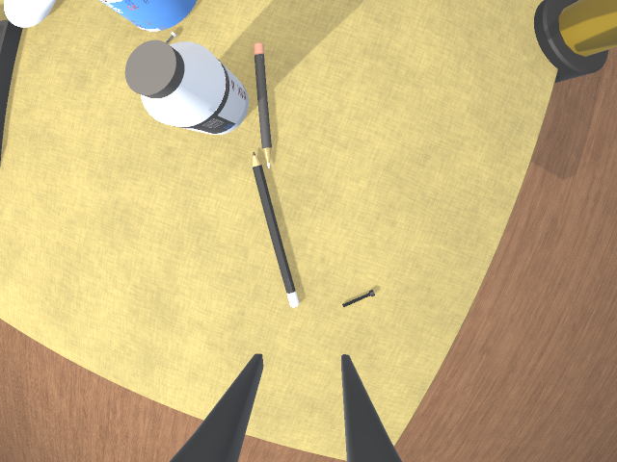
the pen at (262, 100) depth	30.1 cm.
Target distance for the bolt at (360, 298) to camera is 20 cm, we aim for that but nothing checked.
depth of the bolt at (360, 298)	33.5 cm.
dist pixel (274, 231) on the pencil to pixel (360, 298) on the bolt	9.9 cm.
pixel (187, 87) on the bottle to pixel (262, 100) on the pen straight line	11.6 cm.
